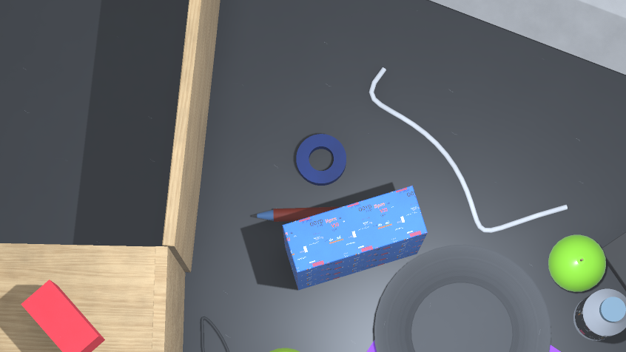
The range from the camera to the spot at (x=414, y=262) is 2.28 m.
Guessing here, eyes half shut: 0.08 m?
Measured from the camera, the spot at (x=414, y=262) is 2.28 m away.
